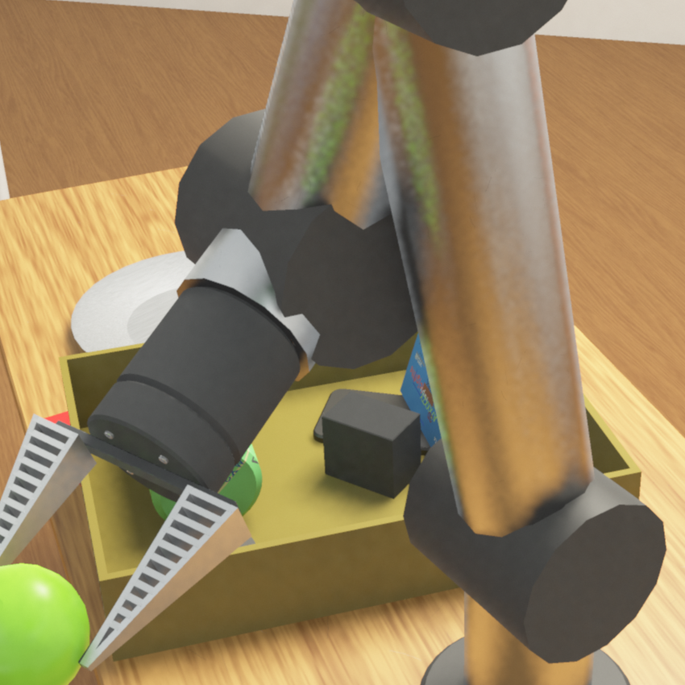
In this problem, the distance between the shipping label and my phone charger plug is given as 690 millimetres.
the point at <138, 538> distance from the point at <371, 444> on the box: 198 millimetres
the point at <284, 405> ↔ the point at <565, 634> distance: 507 millimetres
